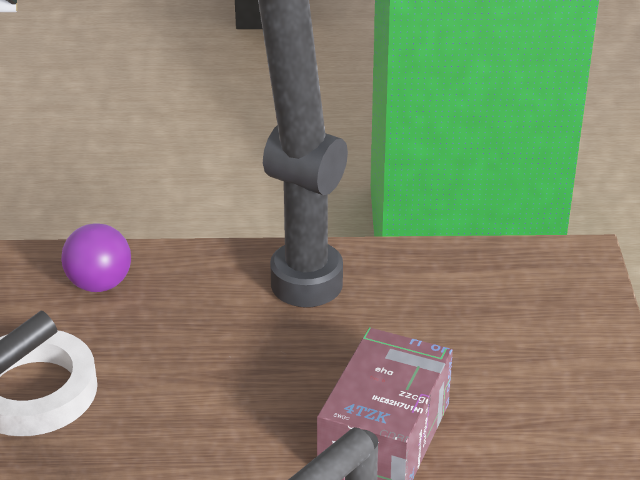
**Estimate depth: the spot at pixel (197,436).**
1147 mm

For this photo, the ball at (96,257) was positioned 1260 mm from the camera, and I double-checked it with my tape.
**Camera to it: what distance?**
1260 mm

